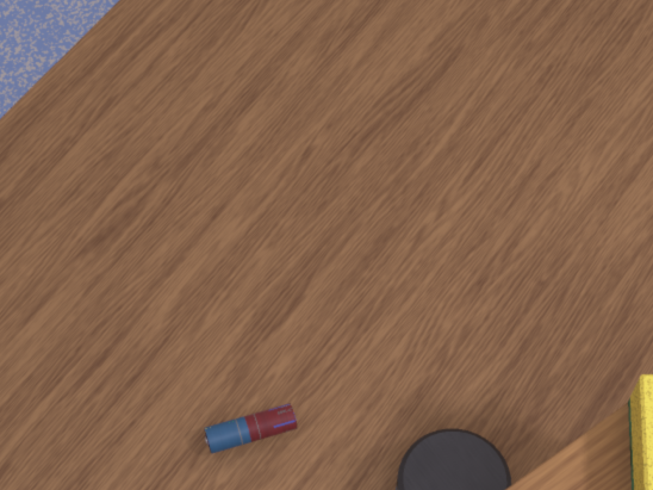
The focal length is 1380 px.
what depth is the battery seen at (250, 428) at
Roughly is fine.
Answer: 106 cm
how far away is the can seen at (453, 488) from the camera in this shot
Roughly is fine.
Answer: 102 cm
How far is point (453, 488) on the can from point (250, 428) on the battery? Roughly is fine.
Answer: 16 cm
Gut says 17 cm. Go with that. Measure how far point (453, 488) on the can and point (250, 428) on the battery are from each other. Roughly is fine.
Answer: 16 cm
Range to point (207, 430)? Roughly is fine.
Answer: 106 cm
